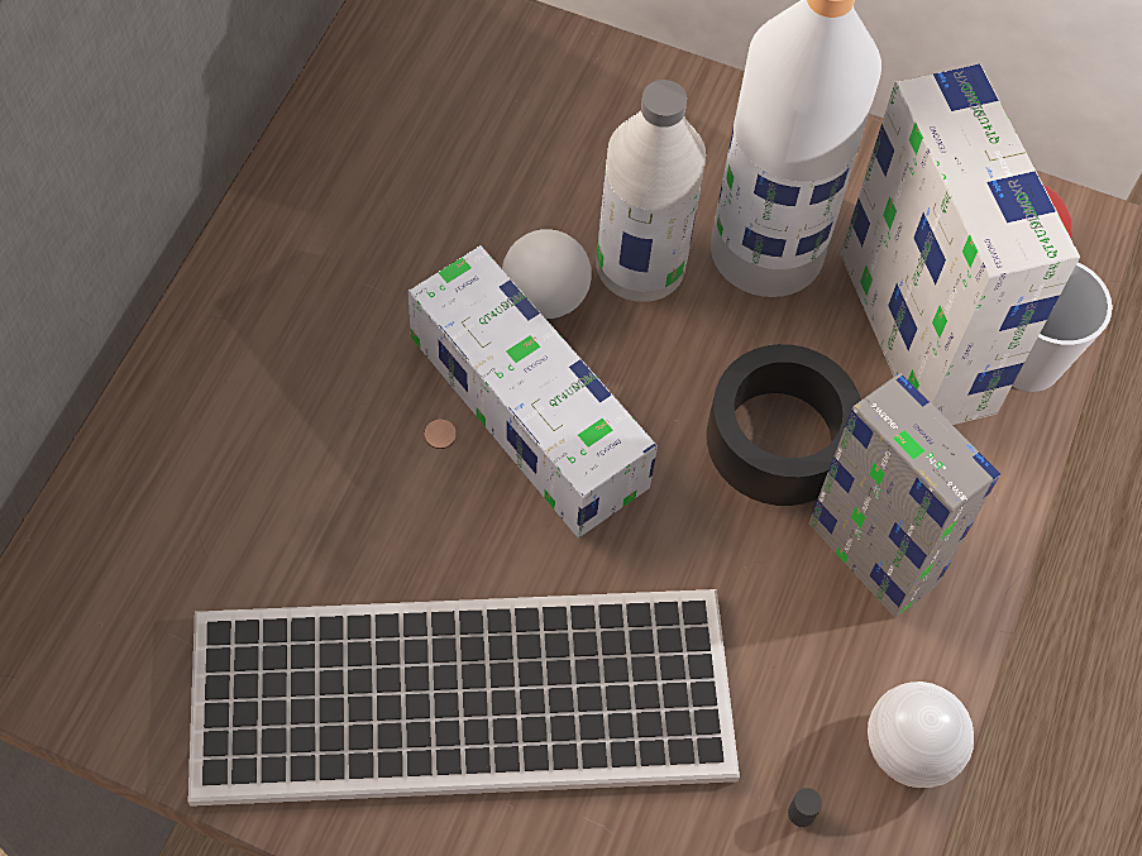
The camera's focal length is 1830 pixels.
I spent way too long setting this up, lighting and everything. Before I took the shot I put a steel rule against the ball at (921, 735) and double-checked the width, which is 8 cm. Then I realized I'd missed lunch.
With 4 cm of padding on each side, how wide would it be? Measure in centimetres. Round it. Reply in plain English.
Going by the figure you gave, it's 16 cm.
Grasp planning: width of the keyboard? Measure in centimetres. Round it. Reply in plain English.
16 cm
